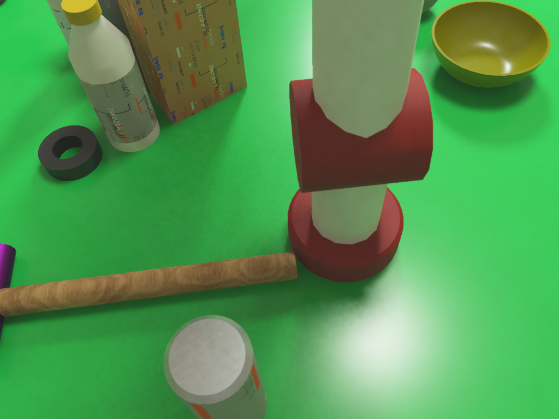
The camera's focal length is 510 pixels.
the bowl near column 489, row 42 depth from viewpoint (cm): 61.8
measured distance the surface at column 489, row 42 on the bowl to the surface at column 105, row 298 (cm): 52
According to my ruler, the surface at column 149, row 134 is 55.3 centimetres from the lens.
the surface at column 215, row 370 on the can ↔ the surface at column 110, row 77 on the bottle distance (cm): 30.3
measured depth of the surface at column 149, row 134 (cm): 55.3
